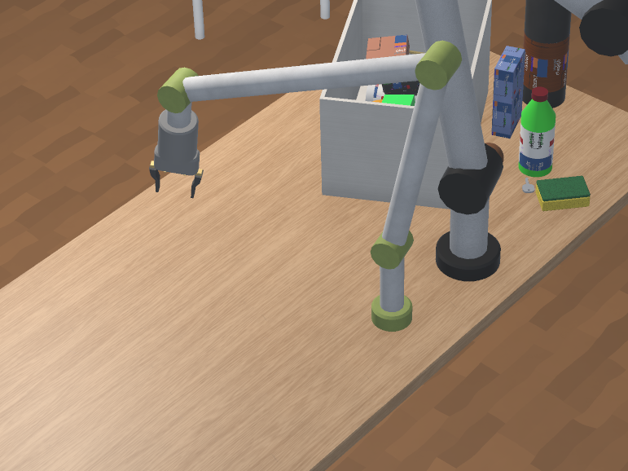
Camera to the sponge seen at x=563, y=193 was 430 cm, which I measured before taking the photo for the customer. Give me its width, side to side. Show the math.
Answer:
Distance ≈ 430.0 cm (your figure)
Opposite edges: (561, 177), (564, 209)
Apparent size = √((564 − 561)² + (209 − 177)²) = 32 px
Focal length ≈ 1880 px
Real size = distance × apparent size ÷ focal length = 430.0 × 32 ÷ 1880 = 7.3 cm
